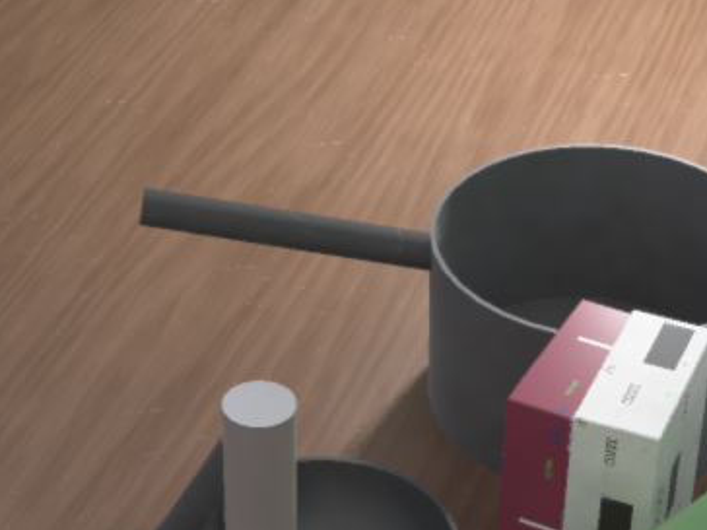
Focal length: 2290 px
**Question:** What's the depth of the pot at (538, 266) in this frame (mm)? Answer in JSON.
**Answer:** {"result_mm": 1446}

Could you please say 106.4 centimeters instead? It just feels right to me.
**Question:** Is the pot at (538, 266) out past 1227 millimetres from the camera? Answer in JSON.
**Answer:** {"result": true}

